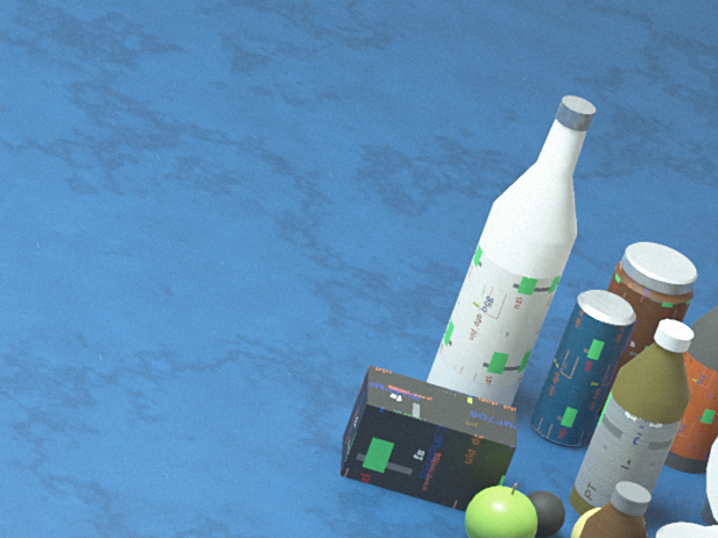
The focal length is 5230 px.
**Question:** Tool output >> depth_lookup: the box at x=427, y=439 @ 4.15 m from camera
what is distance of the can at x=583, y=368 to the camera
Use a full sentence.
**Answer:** The range from the camera to the can at x=583, y=368 is 4.29 m.

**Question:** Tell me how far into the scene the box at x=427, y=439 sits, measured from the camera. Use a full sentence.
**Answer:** Along the camera's viewing axis, the box at x=427, y=439 is 4.15 m out.

